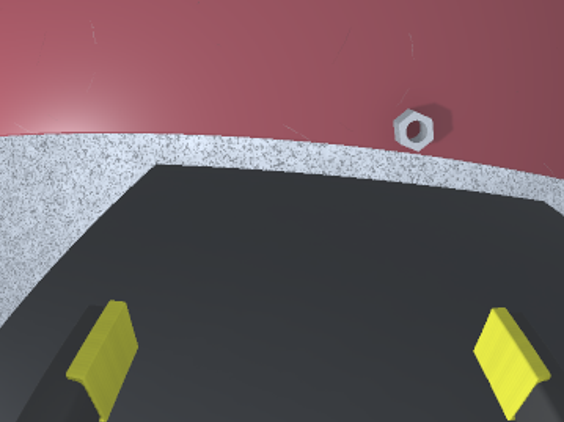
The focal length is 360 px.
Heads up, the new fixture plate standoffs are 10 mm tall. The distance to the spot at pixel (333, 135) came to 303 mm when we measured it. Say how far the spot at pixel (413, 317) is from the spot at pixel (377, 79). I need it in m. It comes to 0.485 m.
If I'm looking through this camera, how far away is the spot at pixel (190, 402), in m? 0.419 m.
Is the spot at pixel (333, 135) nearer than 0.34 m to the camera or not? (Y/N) Y
